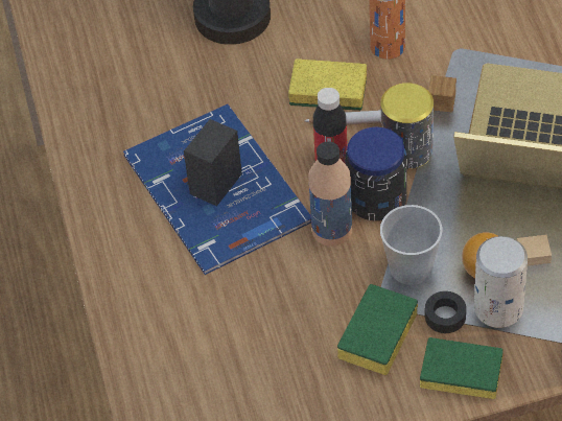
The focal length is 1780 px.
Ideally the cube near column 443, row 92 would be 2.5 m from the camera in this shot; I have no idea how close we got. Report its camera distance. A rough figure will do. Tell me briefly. Roughly 2.6 m.
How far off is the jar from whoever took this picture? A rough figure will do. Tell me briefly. Approximately 2.4 m.
